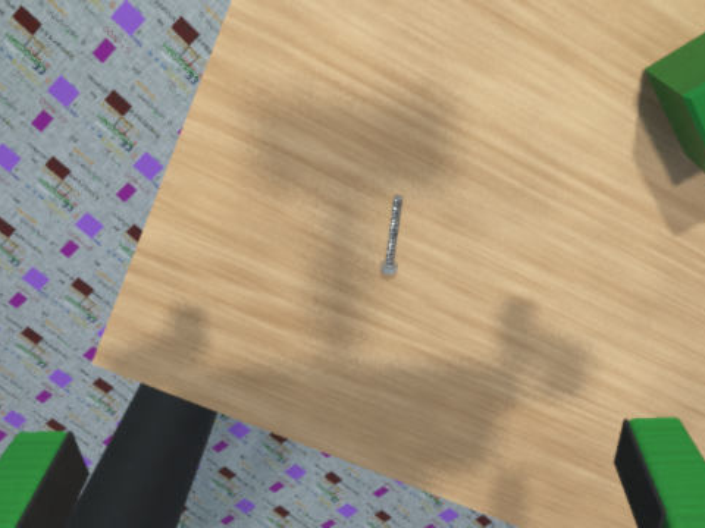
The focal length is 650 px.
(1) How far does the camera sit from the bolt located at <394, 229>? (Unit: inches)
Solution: 8.1 inches
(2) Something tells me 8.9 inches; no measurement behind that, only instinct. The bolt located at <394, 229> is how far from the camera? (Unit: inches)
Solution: 8.1 inches
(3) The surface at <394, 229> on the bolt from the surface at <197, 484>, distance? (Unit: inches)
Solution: 55.2 inches
